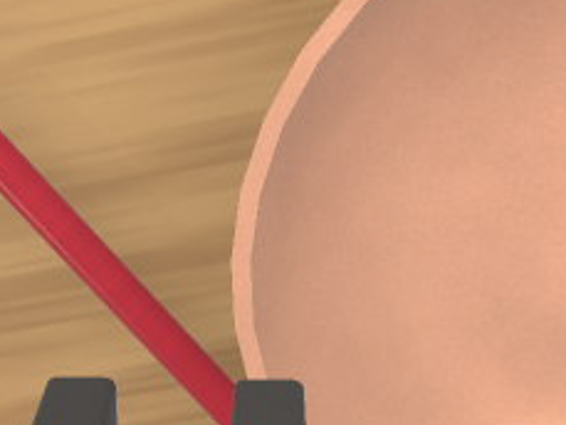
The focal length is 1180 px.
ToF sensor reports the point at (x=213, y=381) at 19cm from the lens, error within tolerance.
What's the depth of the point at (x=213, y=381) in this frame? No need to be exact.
19cm
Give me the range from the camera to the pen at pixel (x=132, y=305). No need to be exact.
18cm
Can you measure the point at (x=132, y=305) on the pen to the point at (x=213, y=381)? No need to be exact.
2cm
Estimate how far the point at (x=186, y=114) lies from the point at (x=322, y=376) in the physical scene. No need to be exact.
4cm
